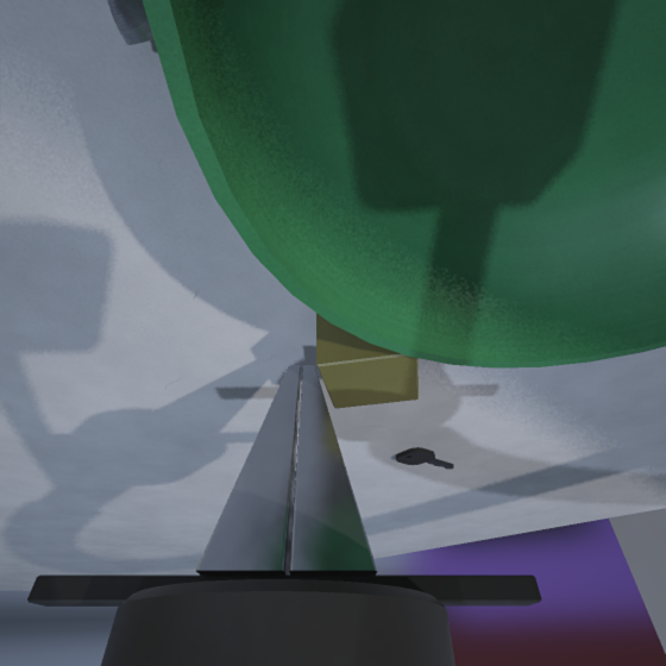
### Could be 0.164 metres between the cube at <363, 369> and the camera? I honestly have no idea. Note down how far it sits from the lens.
0.123 metres

